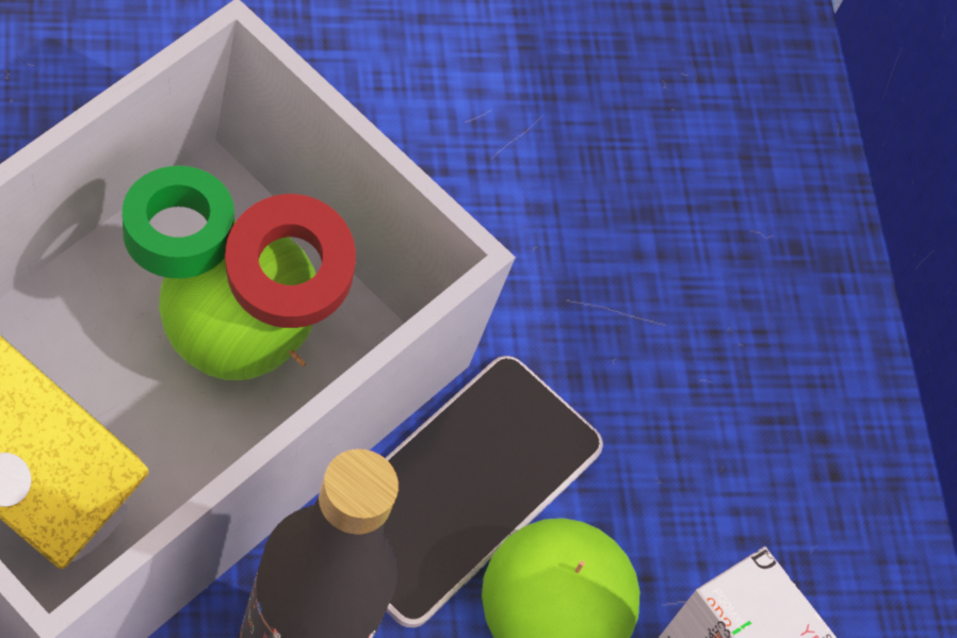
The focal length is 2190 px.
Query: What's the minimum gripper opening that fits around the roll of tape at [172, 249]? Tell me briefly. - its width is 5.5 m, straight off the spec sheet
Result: It looks closer to 5.5 cm, so I'd double-check that 5.5 m.
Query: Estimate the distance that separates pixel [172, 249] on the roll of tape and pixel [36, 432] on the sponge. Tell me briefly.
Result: 11.5 cm
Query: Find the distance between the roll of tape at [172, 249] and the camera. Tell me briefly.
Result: 107.6 cm, roughly.
